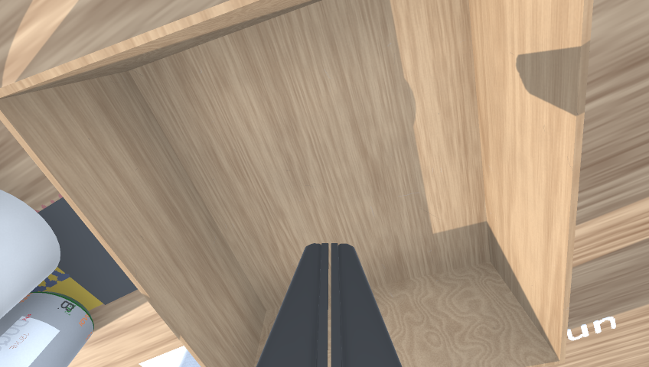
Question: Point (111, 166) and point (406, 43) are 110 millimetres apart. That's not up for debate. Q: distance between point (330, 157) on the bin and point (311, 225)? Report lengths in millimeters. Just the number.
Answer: 38

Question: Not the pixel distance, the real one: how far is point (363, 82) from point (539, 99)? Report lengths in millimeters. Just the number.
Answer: 59

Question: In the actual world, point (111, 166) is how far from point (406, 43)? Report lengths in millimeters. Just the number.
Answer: 110

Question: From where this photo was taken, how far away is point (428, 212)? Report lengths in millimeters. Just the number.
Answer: 146

